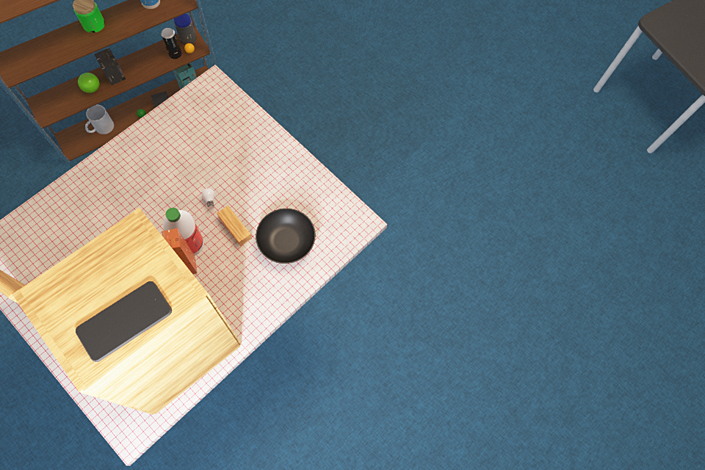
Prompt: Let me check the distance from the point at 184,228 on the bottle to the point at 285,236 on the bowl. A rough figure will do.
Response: roughly 10 inches

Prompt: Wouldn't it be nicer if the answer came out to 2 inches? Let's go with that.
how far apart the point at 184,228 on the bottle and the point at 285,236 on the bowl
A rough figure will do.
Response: roughly 10 inches

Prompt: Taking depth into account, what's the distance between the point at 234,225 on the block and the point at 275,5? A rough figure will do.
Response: roughly 71 inches

